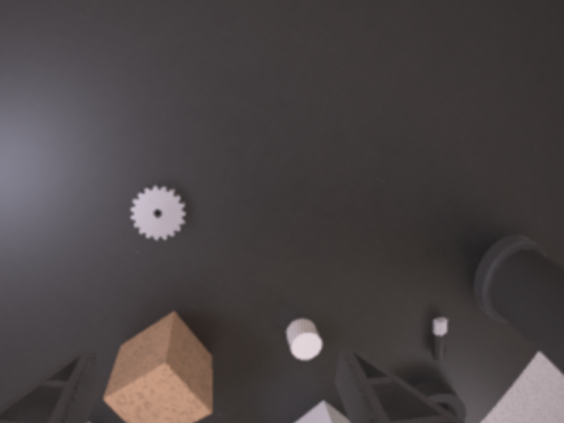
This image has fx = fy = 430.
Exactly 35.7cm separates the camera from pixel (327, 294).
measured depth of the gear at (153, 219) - 30.9cm
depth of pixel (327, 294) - 35.7cm
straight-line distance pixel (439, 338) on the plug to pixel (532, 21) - 30.6cm
